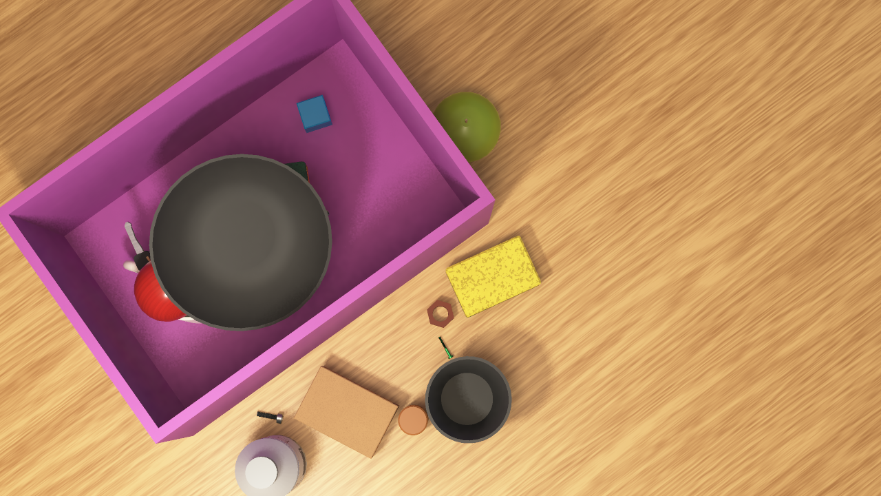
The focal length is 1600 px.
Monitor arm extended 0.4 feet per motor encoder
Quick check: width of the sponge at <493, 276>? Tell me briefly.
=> It's about 0.2 feet across.
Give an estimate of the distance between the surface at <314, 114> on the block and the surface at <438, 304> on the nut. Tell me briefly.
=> About 0.8 feet apart.
